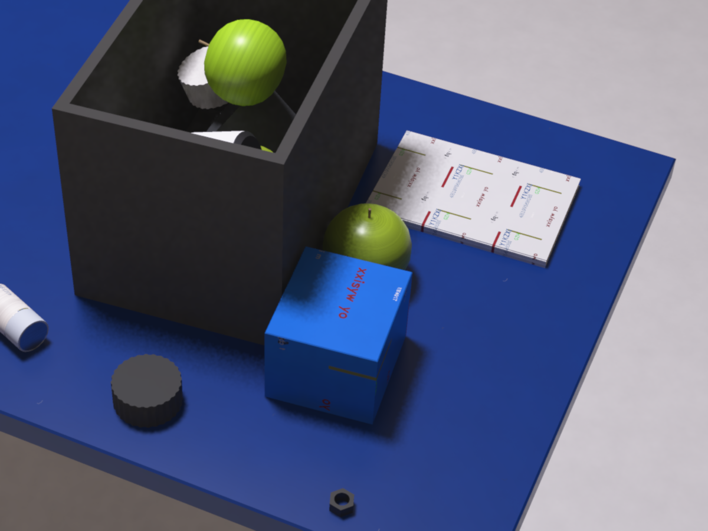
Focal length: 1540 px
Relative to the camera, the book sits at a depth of 1.51 m.
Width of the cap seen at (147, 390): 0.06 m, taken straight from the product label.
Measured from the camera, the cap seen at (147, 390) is 1.34 m away.
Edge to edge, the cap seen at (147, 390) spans 0.06 m.
